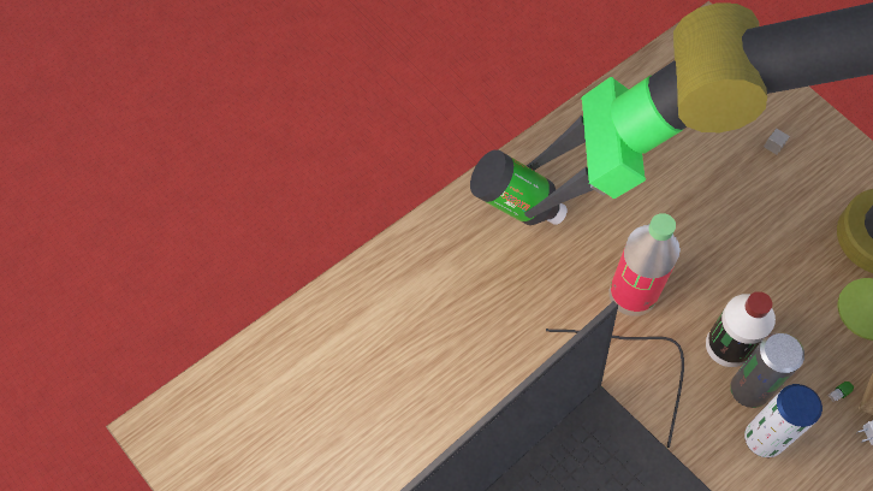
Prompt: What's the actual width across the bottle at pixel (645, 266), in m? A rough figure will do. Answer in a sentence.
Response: The bottle at pixel (645, 266) measures 0.06 metres across.

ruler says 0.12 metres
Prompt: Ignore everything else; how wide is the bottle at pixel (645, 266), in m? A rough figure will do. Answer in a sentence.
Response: The true width of the bottle at pixel (645, 266) is 0.12 metres.

